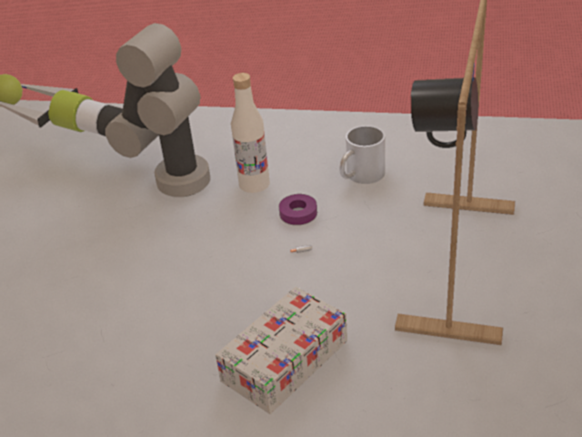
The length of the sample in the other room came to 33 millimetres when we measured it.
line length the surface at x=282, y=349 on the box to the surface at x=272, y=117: 731 millimetres
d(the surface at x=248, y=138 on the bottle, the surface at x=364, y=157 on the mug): 217 millimetres
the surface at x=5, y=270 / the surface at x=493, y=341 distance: 834 millimetres
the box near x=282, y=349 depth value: 1191 millimetres
